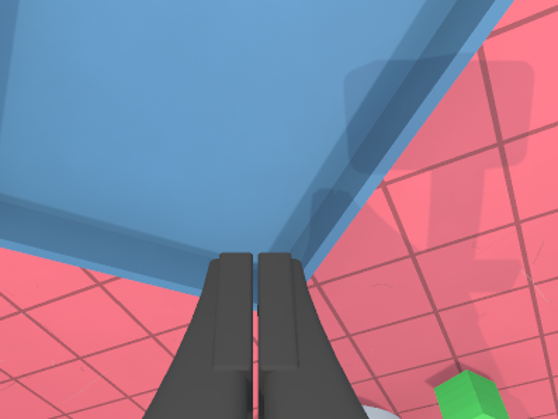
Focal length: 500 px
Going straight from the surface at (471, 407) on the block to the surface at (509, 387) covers 0.046 m.
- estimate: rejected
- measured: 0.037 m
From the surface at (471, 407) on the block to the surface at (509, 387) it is 0.037 m.
